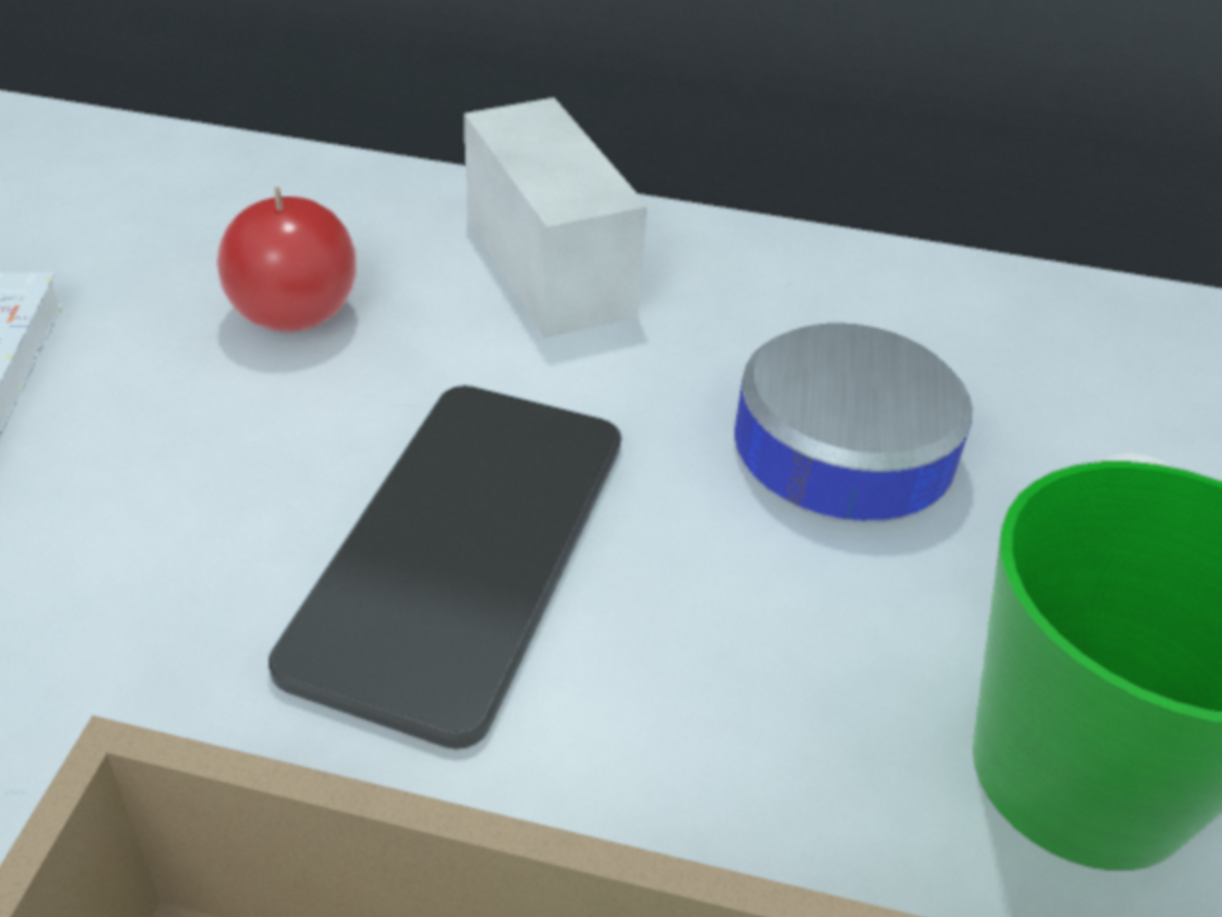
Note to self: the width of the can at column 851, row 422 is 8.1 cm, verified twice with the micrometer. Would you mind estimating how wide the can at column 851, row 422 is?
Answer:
8.1 cm.
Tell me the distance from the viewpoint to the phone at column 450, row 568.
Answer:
43.2 cm.
